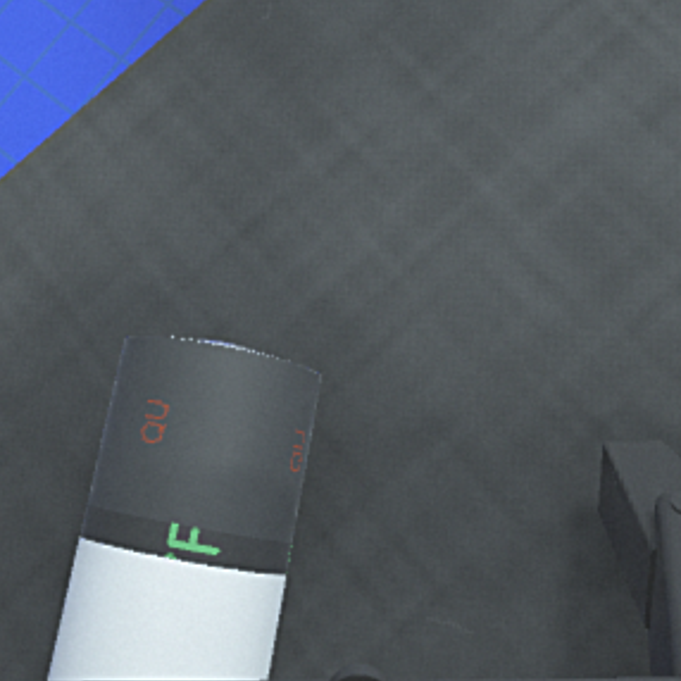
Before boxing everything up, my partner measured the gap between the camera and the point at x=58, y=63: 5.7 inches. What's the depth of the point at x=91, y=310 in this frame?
5.4 inches
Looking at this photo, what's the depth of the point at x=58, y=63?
5.7 inches
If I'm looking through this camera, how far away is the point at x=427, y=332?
5.1 inches
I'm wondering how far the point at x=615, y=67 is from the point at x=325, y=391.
2 inches
